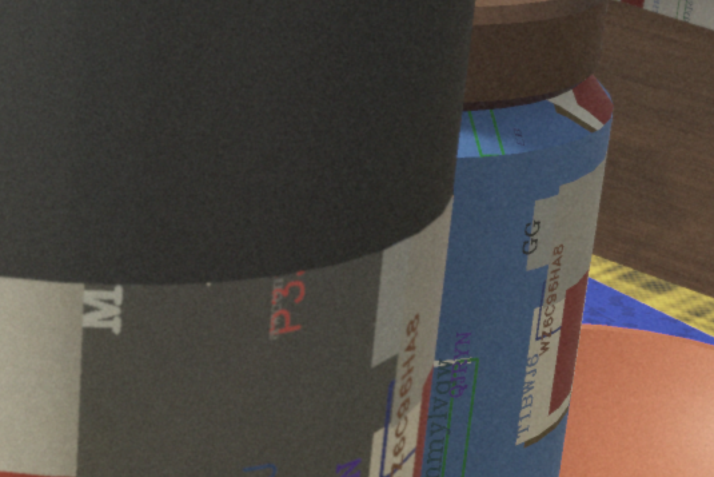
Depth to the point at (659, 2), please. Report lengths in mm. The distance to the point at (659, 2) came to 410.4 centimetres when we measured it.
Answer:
4104
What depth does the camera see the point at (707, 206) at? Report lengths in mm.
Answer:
2977
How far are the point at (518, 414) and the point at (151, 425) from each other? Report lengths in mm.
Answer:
138
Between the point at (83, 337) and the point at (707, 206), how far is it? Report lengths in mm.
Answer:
2843
